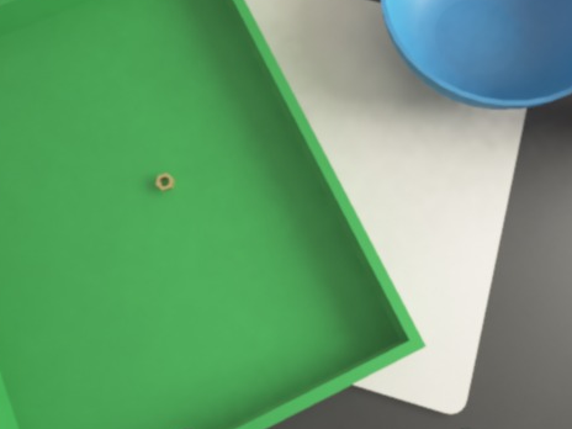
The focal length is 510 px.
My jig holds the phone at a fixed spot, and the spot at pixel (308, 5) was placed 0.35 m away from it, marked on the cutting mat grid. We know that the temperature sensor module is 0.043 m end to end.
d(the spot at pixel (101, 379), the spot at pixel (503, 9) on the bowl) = 0.347 m
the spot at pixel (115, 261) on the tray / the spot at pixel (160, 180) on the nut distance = 0.056 m
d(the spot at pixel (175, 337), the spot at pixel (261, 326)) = 0.051 m
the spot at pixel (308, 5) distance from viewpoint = 0.35 m
